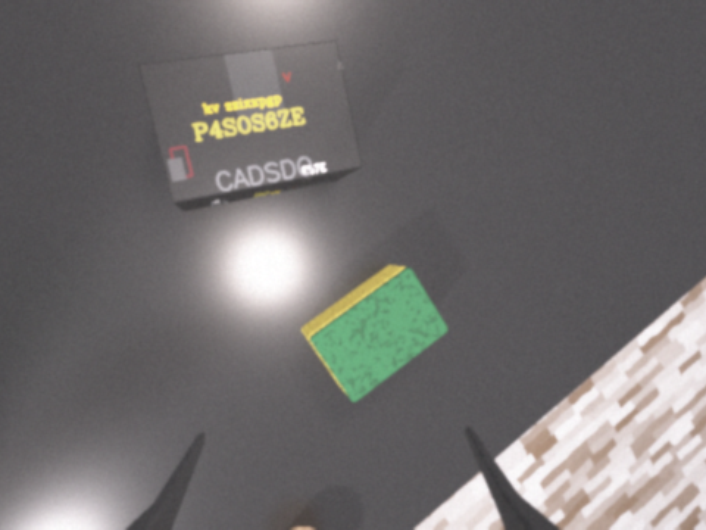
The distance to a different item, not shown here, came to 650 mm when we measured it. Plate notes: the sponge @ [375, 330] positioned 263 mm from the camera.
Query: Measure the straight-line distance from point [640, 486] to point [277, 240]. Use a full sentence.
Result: Going straight from point [640, 486] to point [277, 240] covers 1177 mm.
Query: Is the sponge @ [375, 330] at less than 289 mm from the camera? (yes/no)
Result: yes
